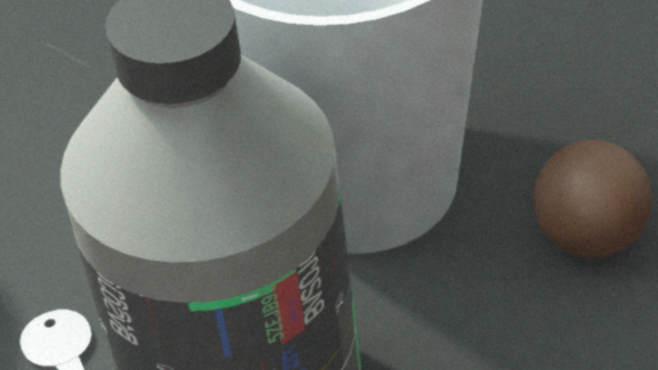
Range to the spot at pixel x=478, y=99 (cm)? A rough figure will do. 59
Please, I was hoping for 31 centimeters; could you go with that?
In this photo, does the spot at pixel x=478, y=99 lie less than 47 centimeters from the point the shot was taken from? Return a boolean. False
